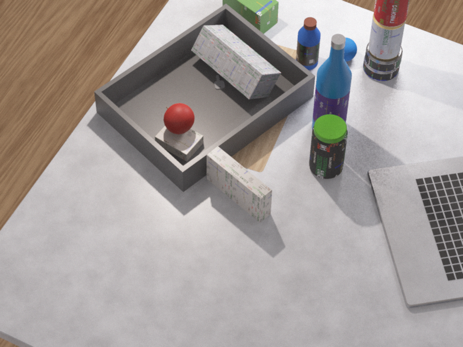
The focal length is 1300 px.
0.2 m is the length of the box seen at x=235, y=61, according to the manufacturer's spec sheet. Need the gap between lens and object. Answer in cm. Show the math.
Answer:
Real span ~ 20.0 cm (from the question)
Edges: (200, 32), (271, 90)
Span in pixels = sqrt((271 - 200)**2 + (90 - 32)**2) = 92 px
Depth = focal length * real span / span in pixels = 1300 * 20.0 / 92 = 282.6 cm
